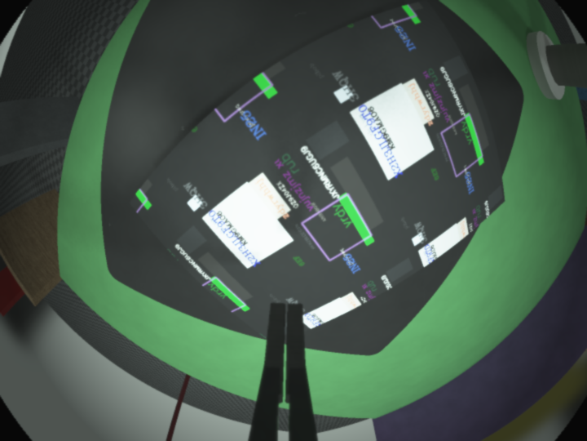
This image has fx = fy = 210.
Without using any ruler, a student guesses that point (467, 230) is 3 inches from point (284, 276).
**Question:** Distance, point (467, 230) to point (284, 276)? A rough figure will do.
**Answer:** approx. 5 inches

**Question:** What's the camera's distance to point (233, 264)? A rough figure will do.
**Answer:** approx. 5 inches

